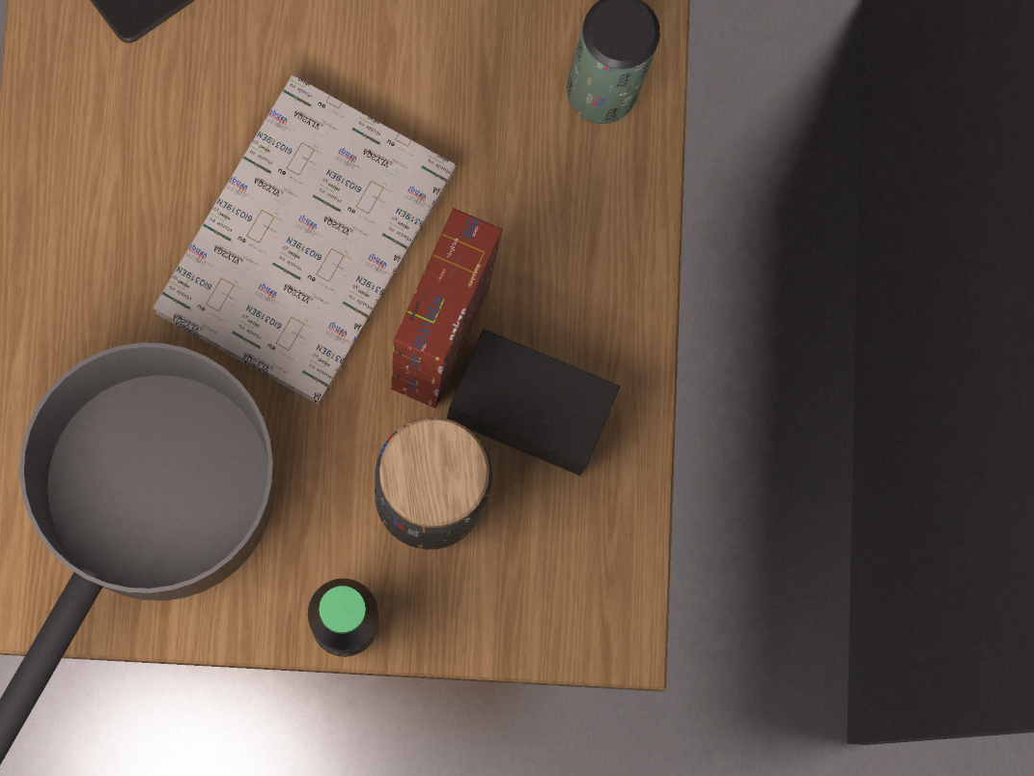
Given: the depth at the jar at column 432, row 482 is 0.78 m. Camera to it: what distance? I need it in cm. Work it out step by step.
Depth = 78.0 cm (given)
So the depth is 78.0 cm.
